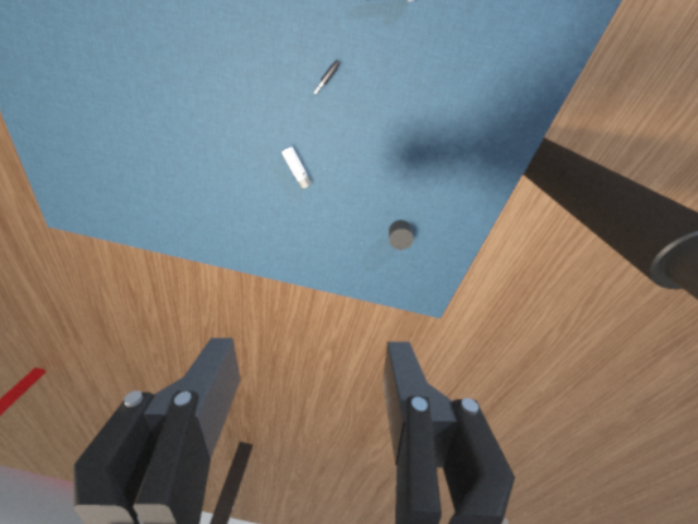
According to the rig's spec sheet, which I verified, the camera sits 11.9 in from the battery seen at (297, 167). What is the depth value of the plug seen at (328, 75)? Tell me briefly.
Depth: 10.2 in.
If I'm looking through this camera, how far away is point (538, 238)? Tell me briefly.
36.9 in from the camera.
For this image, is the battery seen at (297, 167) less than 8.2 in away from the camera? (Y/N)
N
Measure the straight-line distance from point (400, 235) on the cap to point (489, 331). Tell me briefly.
39.8 in
